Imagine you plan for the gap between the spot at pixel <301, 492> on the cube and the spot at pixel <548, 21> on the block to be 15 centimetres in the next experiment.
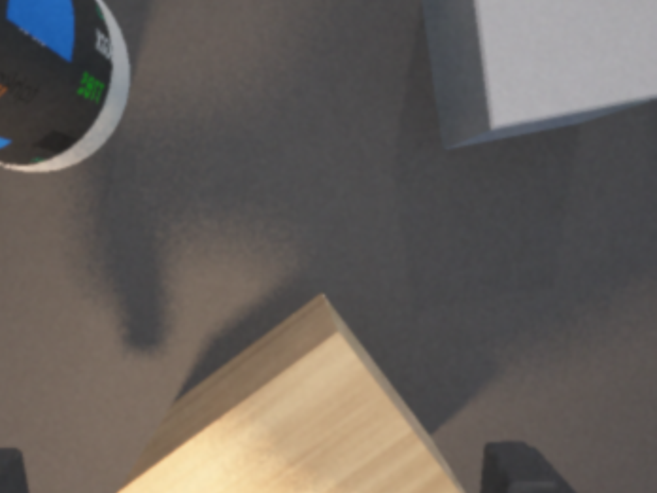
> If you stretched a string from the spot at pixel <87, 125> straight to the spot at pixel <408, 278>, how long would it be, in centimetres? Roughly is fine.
10 centimetres.
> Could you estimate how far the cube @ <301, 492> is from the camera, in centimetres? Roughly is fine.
11 centimetres.
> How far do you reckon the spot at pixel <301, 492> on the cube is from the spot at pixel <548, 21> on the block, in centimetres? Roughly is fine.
11 centimetres.
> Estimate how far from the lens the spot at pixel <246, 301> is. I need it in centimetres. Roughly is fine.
16 centimetres.
